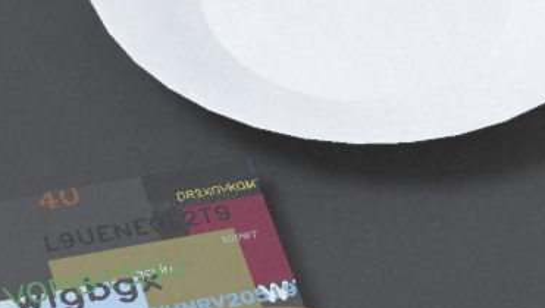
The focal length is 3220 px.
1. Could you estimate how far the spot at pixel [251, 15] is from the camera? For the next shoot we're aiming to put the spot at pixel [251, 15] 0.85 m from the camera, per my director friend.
Roughly 1.019 m
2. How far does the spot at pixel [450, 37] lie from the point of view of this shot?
Roughly 1.014 m
